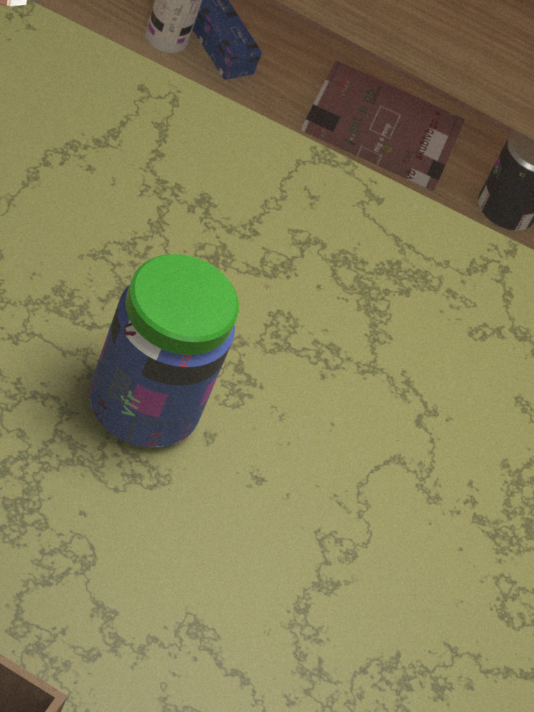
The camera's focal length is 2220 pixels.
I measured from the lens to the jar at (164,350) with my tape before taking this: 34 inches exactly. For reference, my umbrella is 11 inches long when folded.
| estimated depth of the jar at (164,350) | 34 inches |
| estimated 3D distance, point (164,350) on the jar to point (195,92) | 9 inches |
